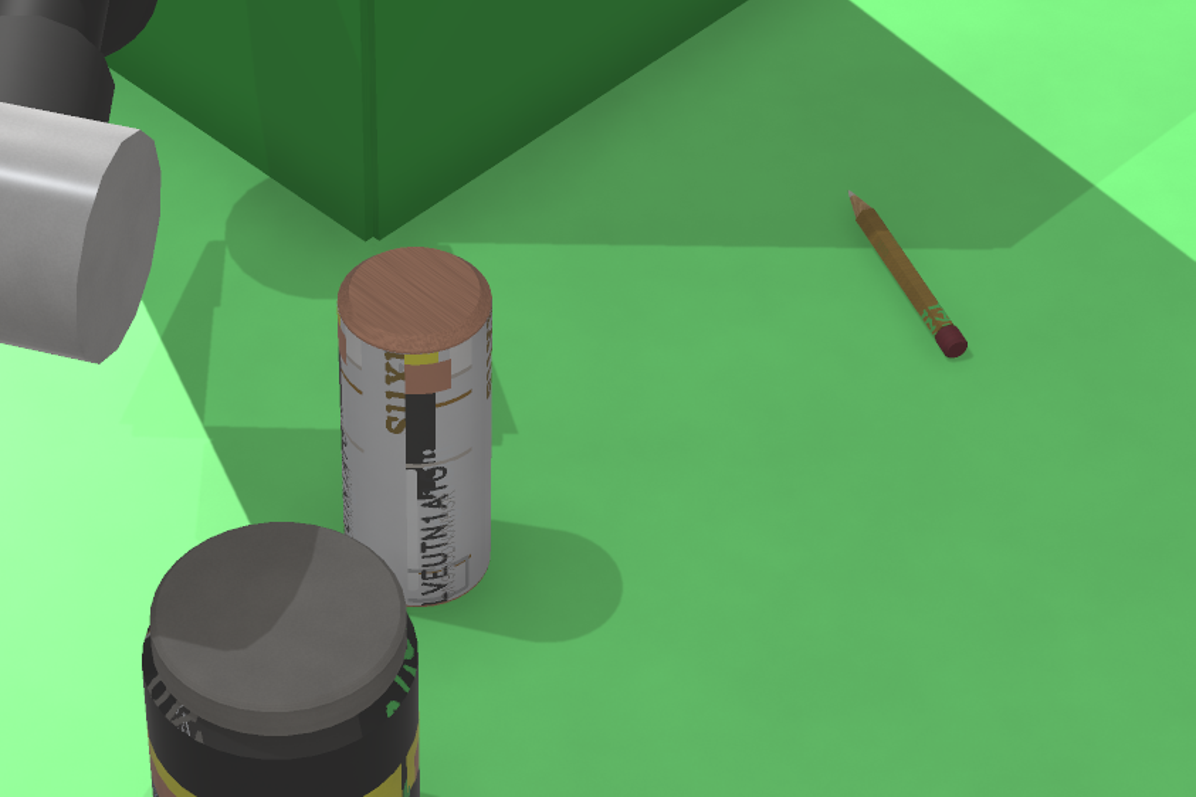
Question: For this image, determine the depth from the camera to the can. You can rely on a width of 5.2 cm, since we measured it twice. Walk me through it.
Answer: Real span = 5.2 cm (your figure)
Edges: (341, 426), (490, 426)
Apparent span = 490 - 341 = 149 px
Focal length ~ 3750 px
Depth = focal length * real span / apparent span = 3750 * 5.2 / 149 = 130.9 cm
